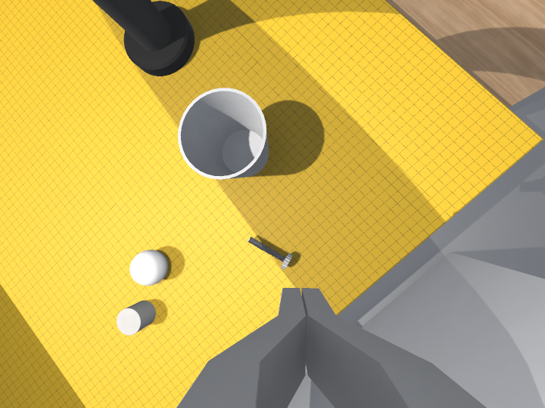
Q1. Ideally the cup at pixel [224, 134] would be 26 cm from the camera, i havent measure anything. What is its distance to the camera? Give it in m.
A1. roughly 0.347 m

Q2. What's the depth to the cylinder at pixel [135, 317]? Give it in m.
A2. roughly 0.337 m

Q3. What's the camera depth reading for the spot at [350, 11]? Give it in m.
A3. roughly 0.341 m

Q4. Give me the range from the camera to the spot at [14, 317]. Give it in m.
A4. roughly 0.402 m

